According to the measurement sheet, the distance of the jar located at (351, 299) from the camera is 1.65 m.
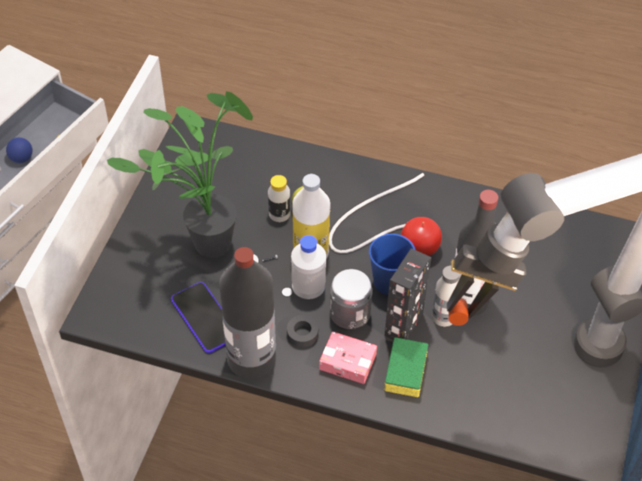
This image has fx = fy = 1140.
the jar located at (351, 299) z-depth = 1.65 m
